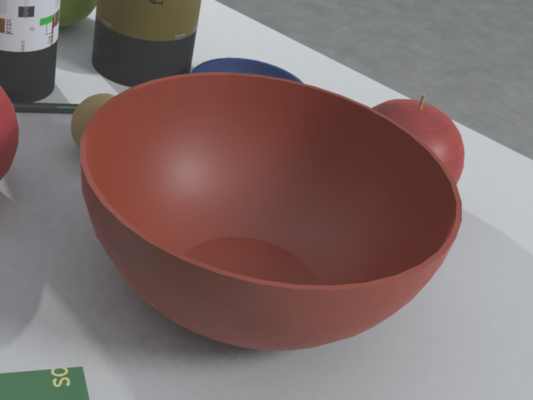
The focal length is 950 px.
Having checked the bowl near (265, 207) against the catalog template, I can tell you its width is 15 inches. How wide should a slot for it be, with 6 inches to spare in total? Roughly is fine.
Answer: 21 inches
